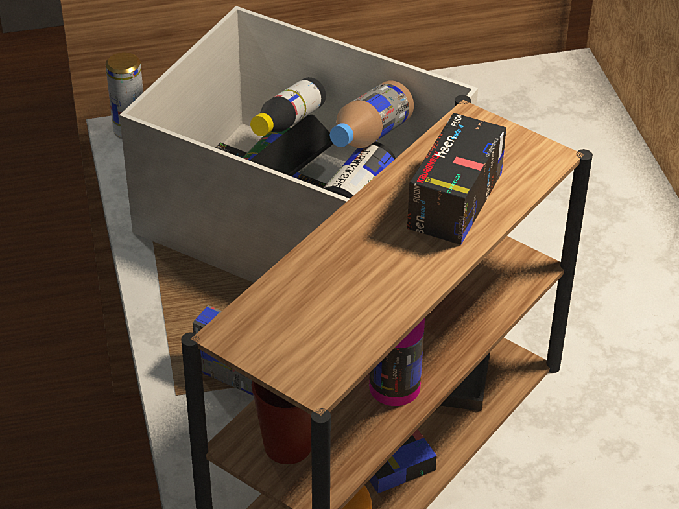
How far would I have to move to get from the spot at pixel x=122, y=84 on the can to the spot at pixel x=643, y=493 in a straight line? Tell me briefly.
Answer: roughly 99cm
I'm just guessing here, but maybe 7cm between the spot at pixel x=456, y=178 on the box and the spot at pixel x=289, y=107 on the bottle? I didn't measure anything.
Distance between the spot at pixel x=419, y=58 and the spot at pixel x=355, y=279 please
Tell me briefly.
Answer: Estimated: 112cm.
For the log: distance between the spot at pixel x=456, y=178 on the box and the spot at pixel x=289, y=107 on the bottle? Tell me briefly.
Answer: It comes to 57cm.
